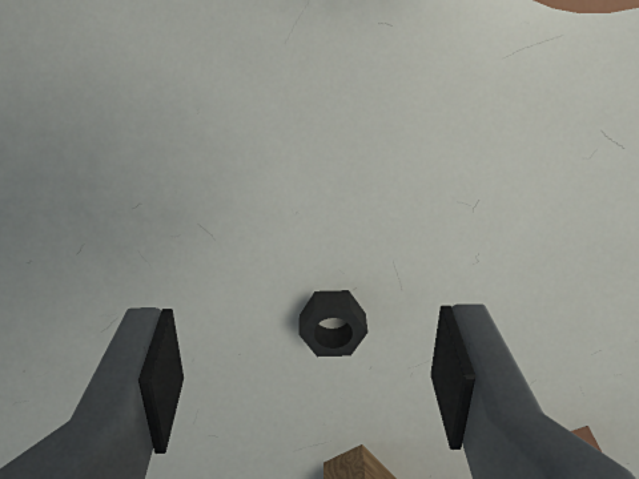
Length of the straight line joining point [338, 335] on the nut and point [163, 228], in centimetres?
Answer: 11cm
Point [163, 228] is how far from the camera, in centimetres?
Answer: 29cm
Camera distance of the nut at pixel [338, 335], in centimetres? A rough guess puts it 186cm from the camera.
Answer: 32cm
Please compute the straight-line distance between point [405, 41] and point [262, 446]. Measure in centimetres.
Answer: 26cm
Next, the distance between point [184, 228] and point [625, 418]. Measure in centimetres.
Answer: 29cm
